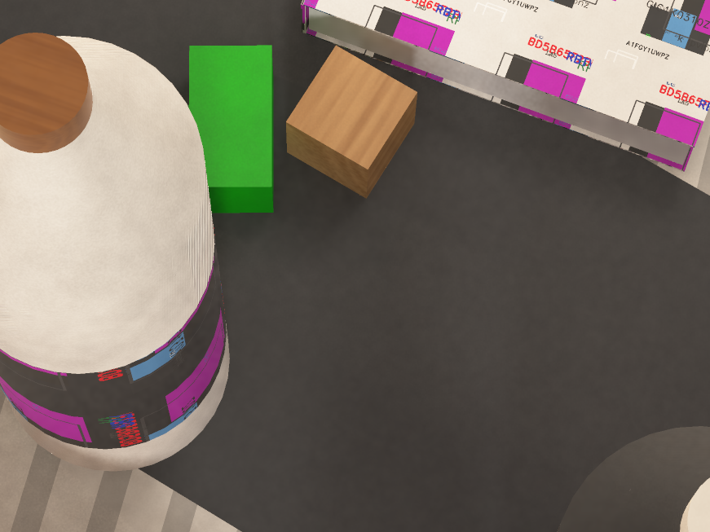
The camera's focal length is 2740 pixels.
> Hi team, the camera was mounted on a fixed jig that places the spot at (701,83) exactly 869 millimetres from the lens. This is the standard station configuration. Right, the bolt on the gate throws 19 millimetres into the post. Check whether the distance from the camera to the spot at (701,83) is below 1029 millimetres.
yes
